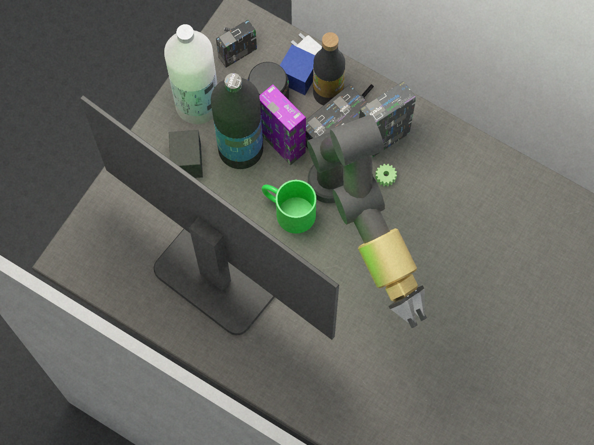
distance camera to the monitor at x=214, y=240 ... 236 cm.
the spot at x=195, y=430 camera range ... 249 cm.
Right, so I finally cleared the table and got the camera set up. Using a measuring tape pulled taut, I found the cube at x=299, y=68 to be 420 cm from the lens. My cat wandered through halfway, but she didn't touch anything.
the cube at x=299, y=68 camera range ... 420 cm.
